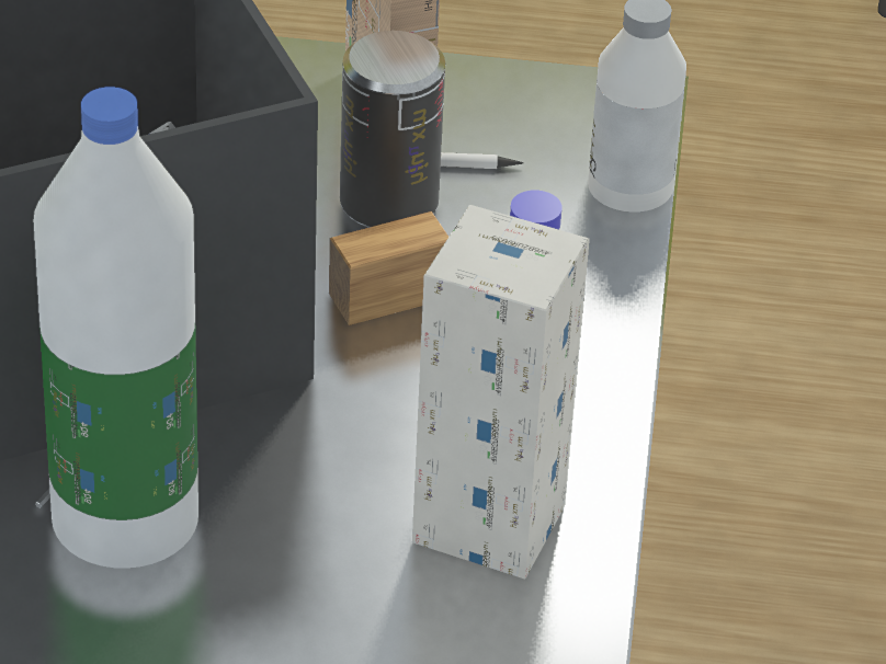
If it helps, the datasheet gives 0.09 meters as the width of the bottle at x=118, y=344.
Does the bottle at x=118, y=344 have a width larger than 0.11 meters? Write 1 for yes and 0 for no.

0

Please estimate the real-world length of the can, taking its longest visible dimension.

0.13 meters.

